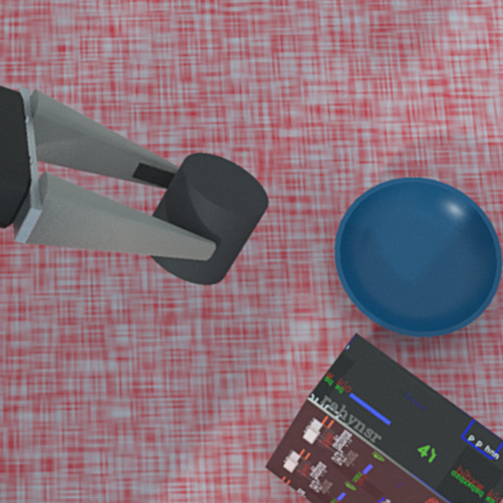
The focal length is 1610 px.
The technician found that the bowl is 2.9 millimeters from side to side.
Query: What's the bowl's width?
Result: Roughly 91 millimeters. The 2.9 millimeters figure must have the wrong number or unit.
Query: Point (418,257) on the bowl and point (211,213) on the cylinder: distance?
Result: about 178 millimeters
